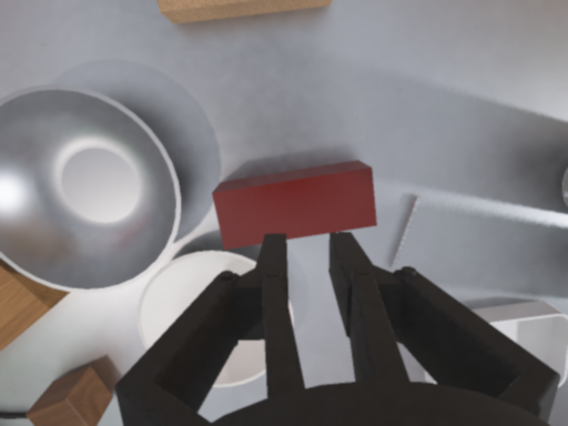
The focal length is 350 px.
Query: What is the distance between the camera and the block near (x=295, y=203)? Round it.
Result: About 0.23 metres.
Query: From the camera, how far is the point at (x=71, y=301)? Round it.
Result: About 0.29 metres.
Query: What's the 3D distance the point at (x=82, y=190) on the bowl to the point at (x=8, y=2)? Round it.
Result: About 0.13 metres.
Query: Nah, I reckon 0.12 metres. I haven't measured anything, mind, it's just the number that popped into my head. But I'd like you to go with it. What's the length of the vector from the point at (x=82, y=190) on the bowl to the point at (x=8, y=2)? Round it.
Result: About 0.13 metres.
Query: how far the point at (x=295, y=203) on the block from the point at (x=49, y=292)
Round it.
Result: About 0.2 metres.
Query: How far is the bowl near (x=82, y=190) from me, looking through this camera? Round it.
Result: About 0.26 metres.
